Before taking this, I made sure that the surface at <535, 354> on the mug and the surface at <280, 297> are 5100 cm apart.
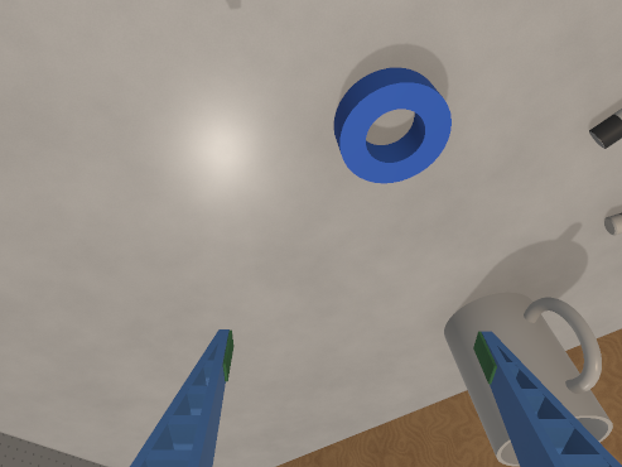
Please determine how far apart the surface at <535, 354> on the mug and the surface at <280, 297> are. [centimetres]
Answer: About 19.1 cm, going by the photo. Is 5100 cm a typo?
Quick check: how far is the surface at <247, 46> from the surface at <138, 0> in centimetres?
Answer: Roughly 5.2 cm in a straight line.
